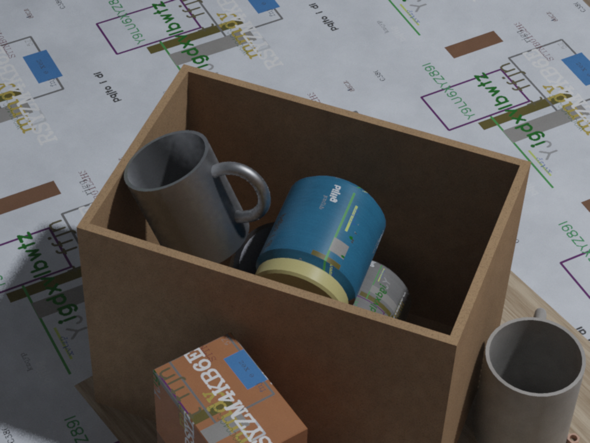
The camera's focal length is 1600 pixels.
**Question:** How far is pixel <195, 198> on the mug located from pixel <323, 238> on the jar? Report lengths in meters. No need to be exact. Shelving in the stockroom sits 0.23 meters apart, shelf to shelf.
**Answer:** 0.1

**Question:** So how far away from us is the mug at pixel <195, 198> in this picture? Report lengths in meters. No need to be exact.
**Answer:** 1.22

